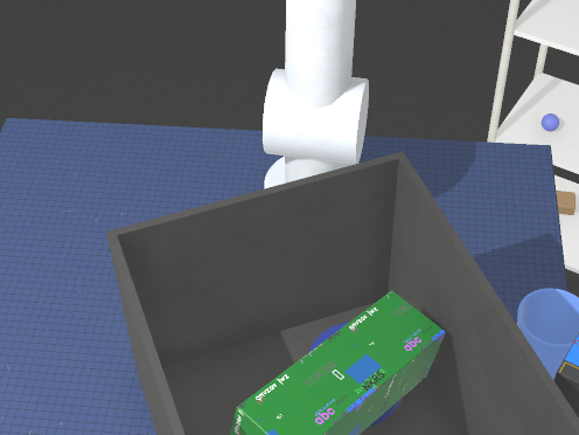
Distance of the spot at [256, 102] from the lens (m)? 2.866 m.
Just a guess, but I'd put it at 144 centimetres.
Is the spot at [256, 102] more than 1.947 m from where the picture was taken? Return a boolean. True
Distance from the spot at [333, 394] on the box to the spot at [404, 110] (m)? 1.999 m.
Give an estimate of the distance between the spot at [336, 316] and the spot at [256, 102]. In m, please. 1.783 m.
